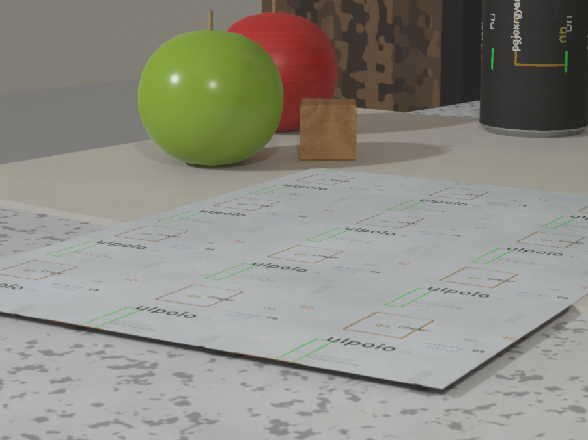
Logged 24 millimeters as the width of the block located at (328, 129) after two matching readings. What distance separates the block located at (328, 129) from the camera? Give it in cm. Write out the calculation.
Actual size ≈ 2.4 cm (your figure)
Edge pixels: (300, 129), (356, 129)
Apparent size = 356 − 300 = 56 px
Focal length ≈ 1470 px
Distance = focal length × actual size ÷ apparent size = 1470 × 2.4 ÷ 56 = 63.0 cm
